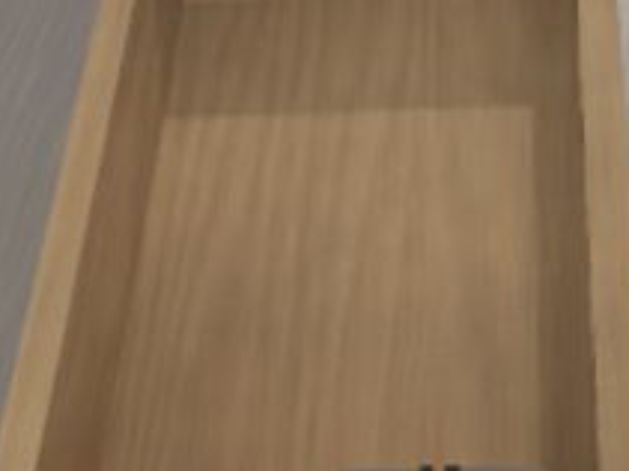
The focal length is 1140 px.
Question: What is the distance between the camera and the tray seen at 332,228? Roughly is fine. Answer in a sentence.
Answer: The tray seen at 332,228 sits about 9 in away.

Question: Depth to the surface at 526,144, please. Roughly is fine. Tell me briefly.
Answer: About 9 in from the camera.

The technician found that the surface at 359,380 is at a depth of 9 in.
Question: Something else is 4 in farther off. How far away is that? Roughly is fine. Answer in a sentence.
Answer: That would be 13 in.

